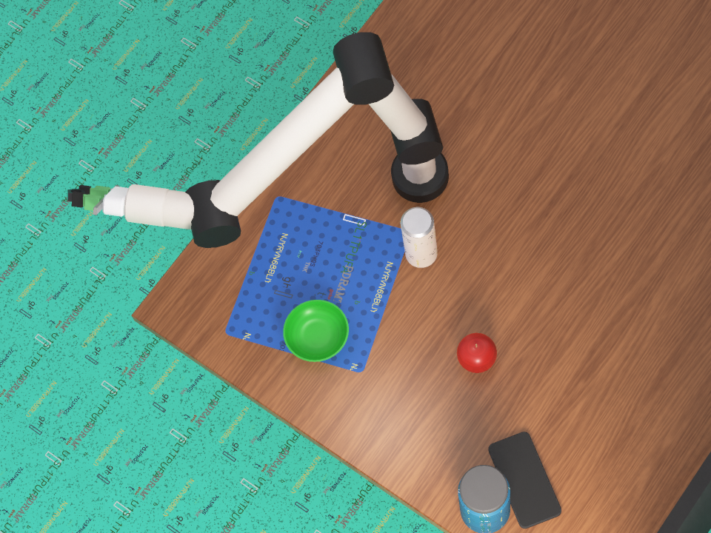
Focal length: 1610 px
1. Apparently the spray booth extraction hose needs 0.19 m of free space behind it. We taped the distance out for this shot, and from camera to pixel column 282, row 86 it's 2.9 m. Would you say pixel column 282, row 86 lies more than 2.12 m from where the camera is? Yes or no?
yes
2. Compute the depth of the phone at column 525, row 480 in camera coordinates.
2.03 m
